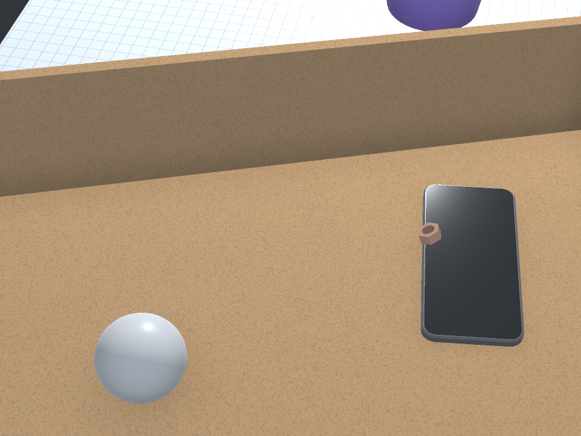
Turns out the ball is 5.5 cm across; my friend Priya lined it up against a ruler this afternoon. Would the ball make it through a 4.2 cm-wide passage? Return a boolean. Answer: False
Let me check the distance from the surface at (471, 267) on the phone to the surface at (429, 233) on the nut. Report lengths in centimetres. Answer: 3.9 cm.
